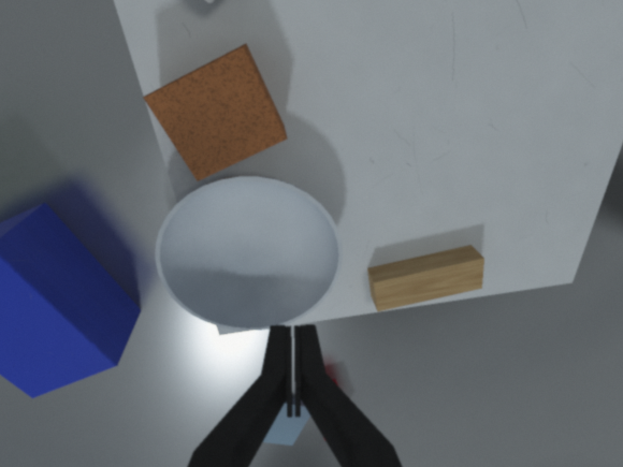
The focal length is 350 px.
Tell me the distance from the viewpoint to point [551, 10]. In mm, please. Maybe 221 mm.
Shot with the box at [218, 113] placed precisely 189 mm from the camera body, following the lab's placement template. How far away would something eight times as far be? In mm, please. That comes to 1512 mm.
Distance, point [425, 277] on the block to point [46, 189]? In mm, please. Straight line: 291 mm.
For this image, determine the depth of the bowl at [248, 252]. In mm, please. It's 276 mm away.
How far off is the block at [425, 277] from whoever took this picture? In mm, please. The depth is 289 mm.
